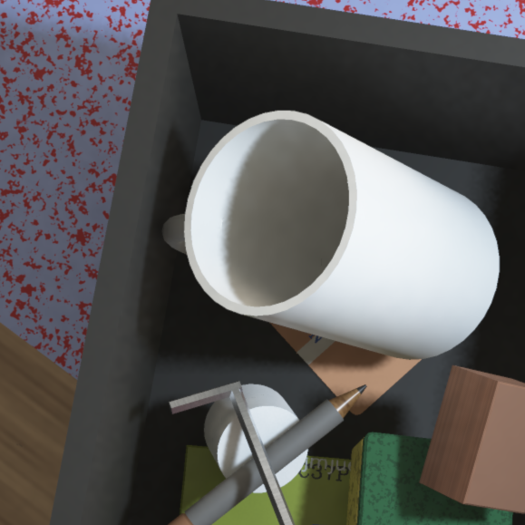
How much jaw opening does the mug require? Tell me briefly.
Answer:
Measured across, the mug comes to 0.07 m.
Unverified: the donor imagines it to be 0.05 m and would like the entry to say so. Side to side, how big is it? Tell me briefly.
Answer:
The width of the mug is 0.07 m.
